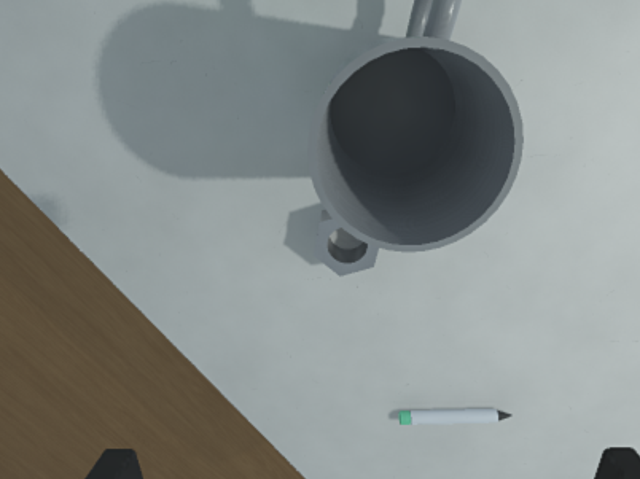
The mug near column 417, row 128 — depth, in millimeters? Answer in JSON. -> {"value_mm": 251}
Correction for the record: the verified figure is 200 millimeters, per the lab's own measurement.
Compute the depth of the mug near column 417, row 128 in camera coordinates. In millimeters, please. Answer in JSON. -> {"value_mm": 200}
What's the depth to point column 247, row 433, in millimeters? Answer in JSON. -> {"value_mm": 1288}
